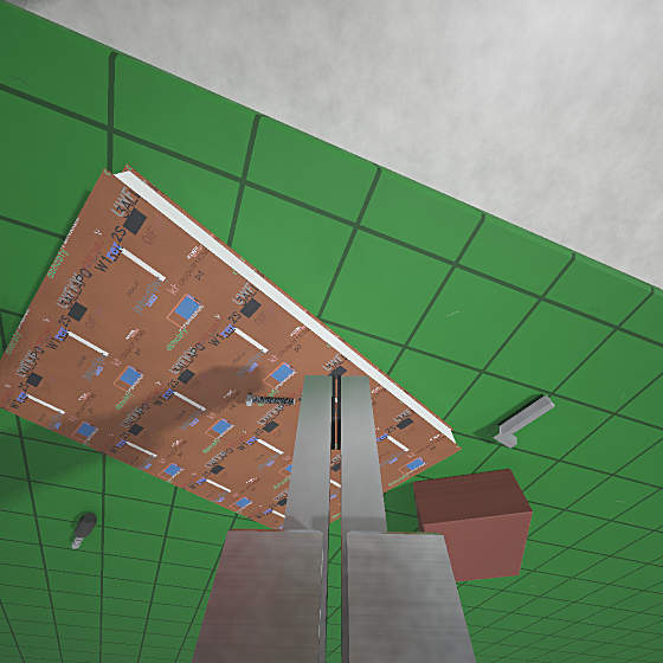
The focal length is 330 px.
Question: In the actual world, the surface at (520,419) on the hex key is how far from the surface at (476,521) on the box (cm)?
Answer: Approx. 7.7 cm

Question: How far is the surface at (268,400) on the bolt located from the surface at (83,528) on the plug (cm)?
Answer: Approx. 21.8 cm

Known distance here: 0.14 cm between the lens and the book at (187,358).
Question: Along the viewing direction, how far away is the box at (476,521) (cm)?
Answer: Approx. 22.1 cm

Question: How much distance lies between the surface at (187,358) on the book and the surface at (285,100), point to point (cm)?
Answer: Approx. 67.9 cm

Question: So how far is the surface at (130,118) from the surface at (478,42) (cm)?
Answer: Approx. 75.2 cm

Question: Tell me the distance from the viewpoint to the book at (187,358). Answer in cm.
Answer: 0.14 cm can't be right. It looks like about 16.4 cm.

